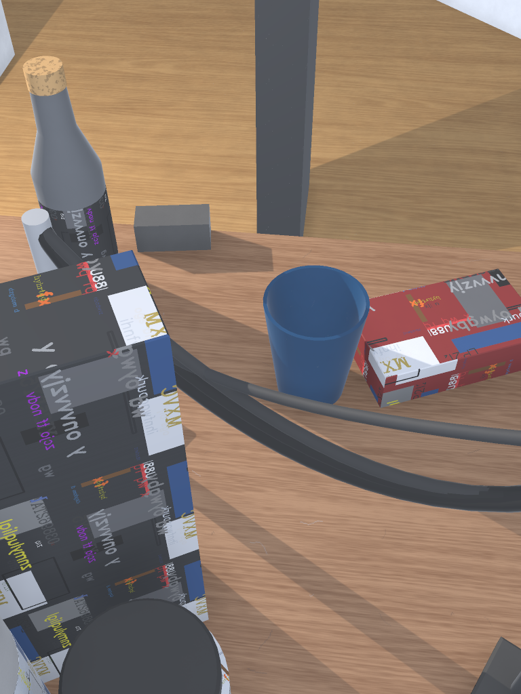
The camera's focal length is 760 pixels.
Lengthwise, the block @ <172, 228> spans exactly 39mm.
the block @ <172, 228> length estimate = 39mm
